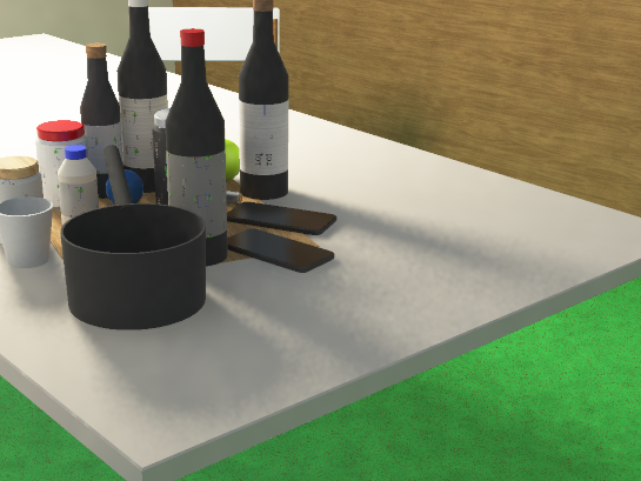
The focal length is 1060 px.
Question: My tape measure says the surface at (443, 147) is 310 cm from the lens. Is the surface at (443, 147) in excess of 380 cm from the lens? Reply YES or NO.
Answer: NO.

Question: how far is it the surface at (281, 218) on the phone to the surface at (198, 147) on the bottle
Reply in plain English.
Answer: Measured in 3D, the distance from the surface at (281, 218) on the phone to the surface at (198, 147) on the bottle is 19 cm.

